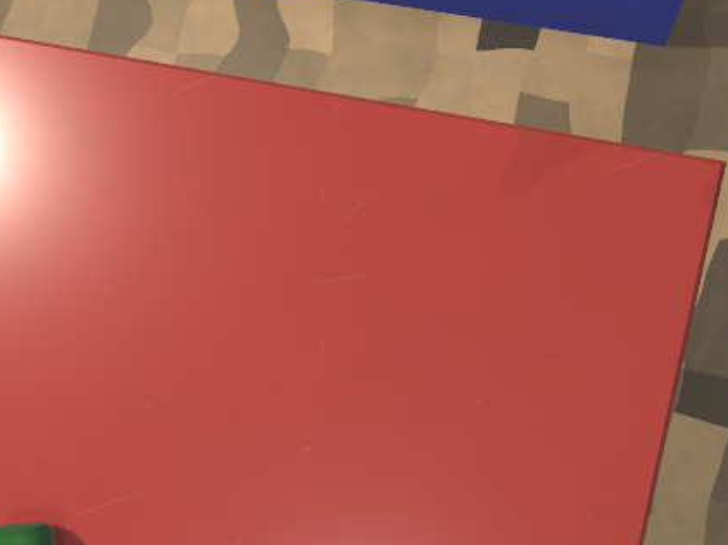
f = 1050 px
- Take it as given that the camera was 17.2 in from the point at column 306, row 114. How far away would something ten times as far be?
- 172 in.
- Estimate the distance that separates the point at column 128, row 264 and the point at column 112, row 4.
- 34.7 in.
